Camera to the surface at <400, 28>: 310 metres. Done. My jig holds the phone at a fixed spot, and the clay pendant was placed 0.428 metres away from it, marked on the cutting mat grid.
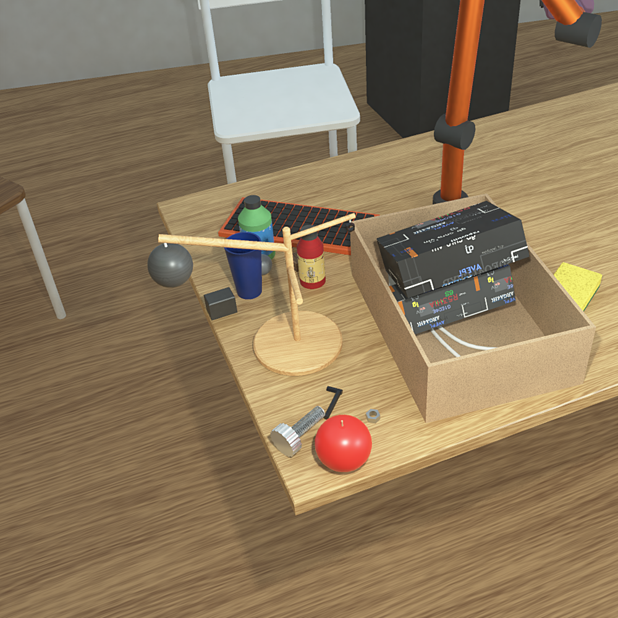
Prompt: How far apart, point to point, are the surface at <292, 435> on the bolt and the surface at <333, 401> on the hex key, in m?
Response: 0.117 metres

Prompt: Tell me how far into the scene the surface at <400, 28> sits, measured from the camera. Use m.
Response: I think there's been a mix-up: it looks like 2.901 metres, not 310 metres.

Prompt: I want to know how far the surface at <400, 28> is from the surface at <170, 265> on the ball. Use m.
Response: 2.057 metres

